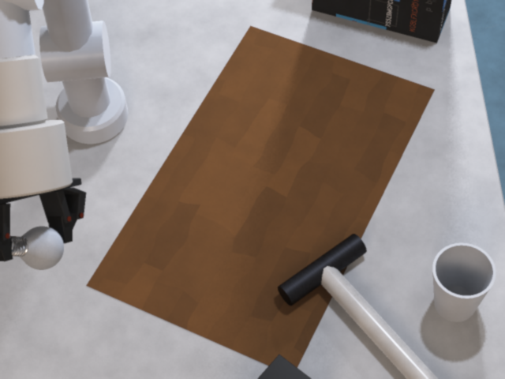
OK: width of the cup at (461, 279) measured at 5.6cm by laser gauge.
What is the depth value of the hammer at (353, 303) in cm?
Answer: 101.7
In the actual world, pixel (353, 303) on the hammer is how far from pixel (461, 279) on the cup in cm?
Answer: 11.1
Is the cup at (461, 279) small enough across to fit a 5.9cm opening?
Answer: Yes
